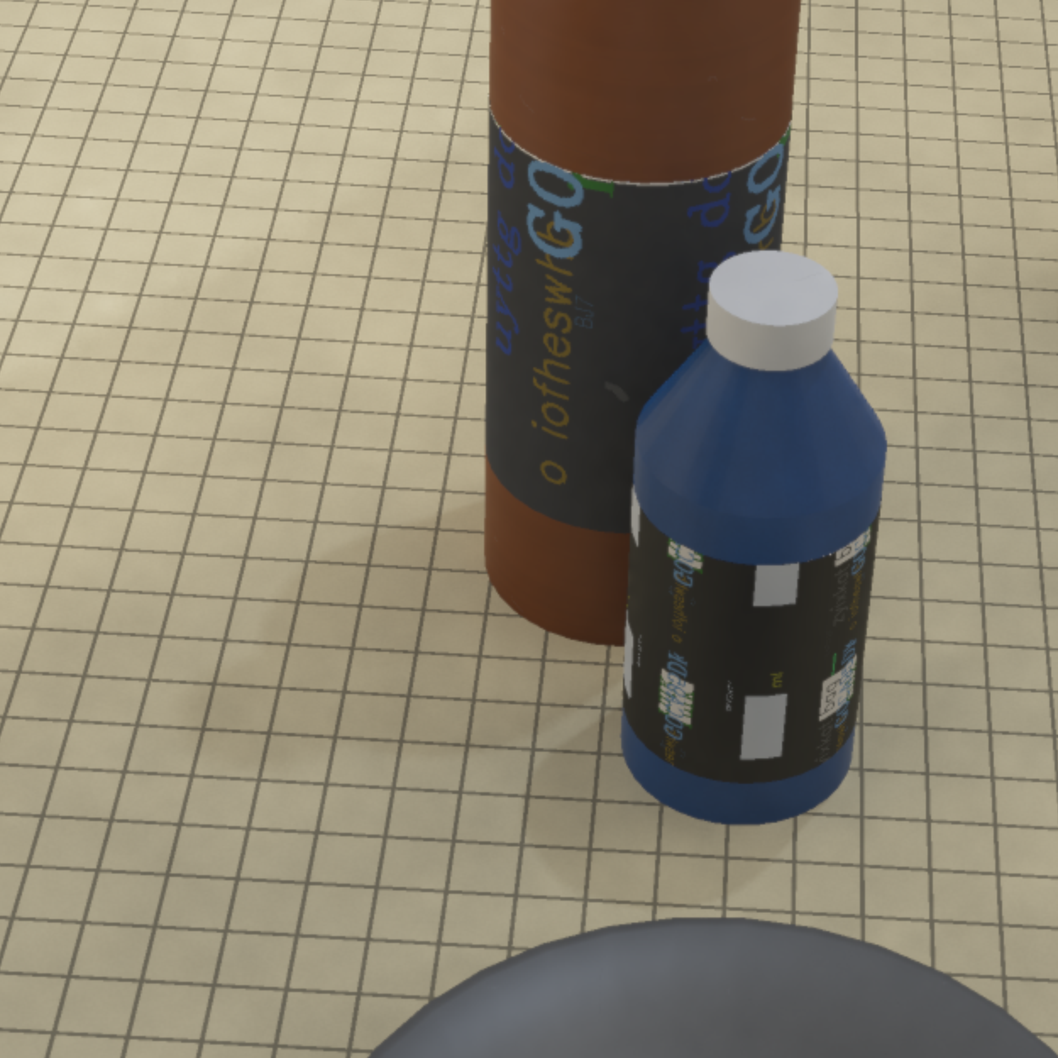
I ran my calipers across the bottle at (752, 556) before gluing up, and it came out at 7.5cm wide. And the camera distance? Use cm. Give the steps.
Real span ≈ 7.5 cm, as given
Edges: (630, 531), (876, 545)
Span in the image = √((876 − 630)² + (545 − 531)²) = 246 px
Focal length ≈ 3010 px
Distance = focal length × real span / span in the image = 3010 × 7.5 / 246 = 91.8 cm
